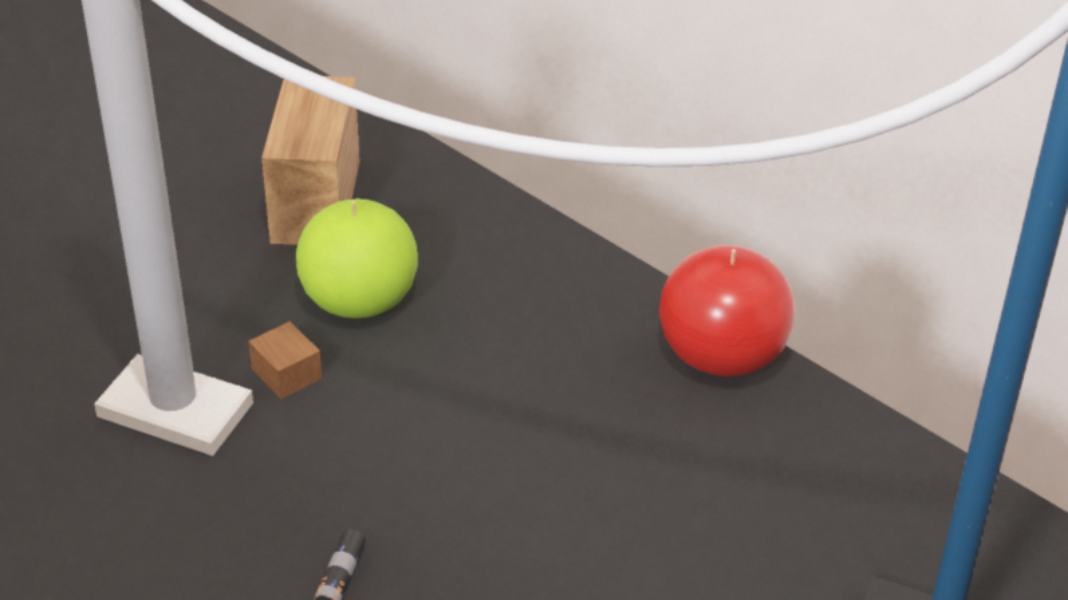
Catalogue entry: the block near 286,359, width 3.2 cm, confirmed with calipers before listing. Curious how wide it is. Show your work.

Physical size ≈ 3.2 cm, as given
Answer: 3.2 cm
